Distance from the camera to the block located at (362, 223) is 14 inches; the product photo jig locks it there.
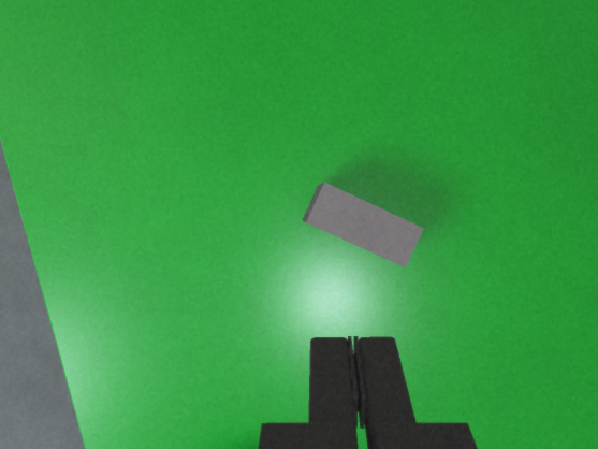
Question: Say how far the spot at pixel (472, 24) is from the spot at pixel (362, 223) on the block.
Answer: About 9.1 inches

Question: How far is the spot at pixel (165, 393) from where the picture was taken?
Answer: About 16.2 inches

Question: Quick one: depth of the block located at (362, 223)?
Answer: 14 inches

